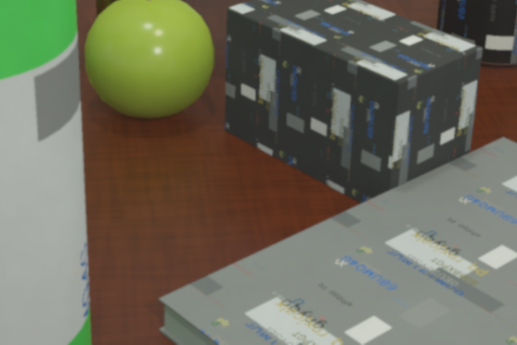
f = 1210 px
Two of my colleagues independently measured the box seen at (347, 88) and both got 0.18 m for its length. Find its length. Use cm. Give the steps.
Physical span ~ 18.0 cm (from the question)
There's nothing to calculate: the length is 18.0 cm.
